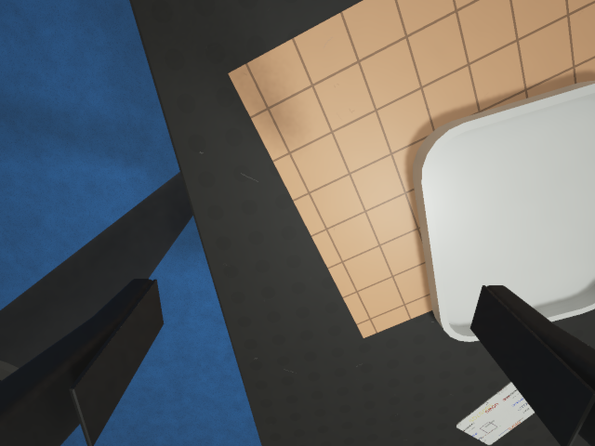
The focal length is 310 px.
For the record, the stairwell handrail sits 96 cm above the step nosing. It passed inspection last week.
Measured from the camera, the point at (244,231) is 21.6 cm away.
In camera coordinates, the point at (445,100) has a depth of 19.1 cm.
